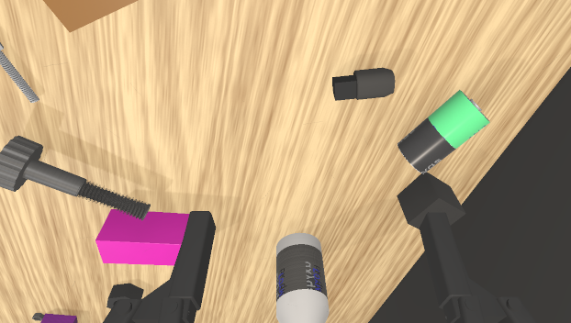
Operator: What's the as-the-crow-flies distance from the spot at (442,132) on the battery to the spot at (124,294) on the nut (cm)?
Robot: 36.2 cm
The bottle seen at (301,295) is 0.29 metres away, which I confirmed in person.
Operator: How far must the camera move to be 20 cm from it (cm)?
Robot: 9 cm
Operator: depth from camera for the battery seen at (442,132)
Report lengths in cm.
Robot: 24.1 cm
